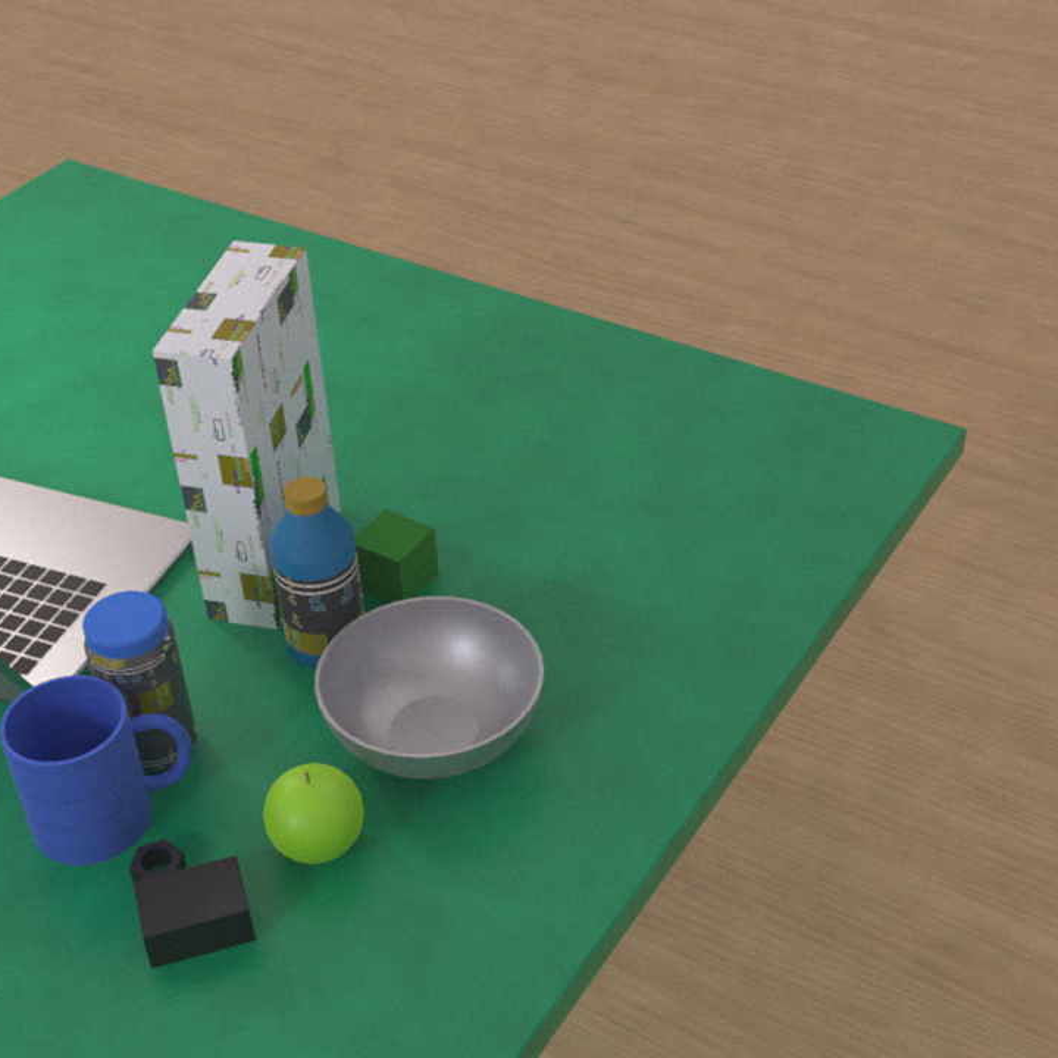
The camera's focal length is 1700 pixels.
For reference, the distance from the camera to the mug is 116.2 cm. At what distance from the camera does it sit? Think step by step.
Depth = 116.2 cm (your figure)
No estimate is needed, so the answer is 116.2 cm.
